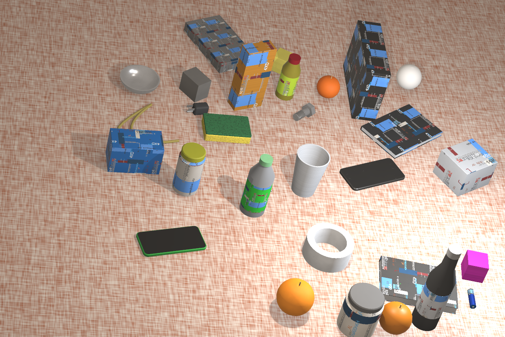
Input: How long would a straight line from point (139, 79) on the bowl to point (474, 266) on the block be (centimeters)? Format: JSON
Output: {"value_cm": 96}
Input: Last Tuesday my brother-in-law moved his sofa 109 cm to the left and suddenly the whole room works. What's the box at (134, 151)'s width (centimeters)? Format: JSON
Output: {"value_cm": 13}
